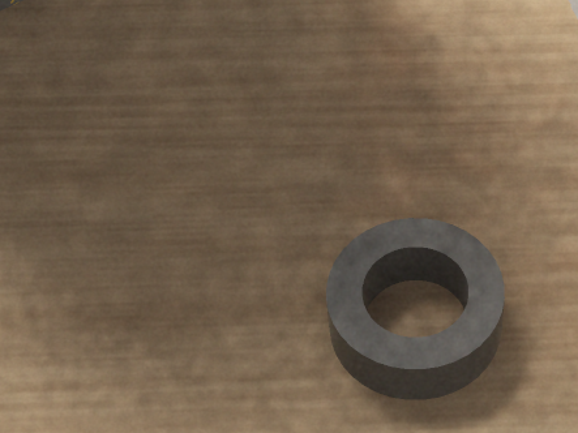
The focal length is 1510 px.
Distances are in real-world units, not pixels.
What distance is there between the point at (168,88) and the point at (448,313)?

13 centimetres

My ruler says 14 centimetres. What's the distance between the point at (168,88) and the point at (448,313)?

14 centimetres

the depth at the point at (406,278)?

50 centimetres

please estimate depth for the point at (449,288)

50 centimetres

